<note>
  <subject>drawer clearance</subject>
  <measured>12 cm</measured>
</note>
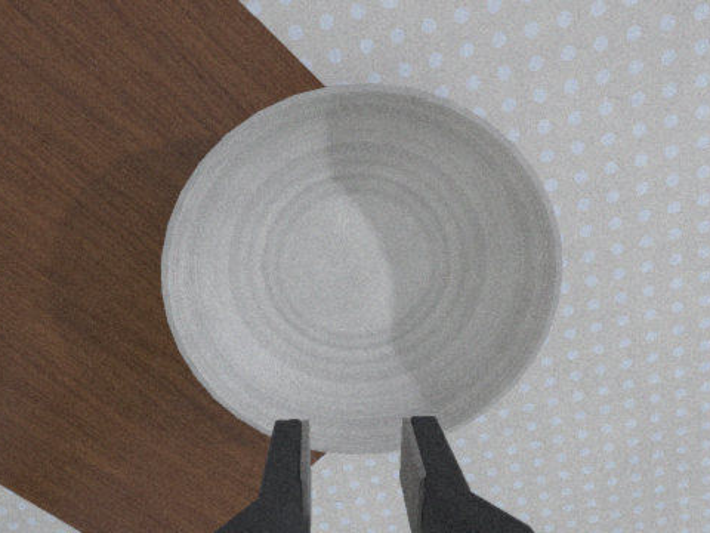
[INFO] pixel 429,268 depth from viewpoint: 26.2 cm
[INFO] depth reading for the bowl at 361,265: 25.9 cm
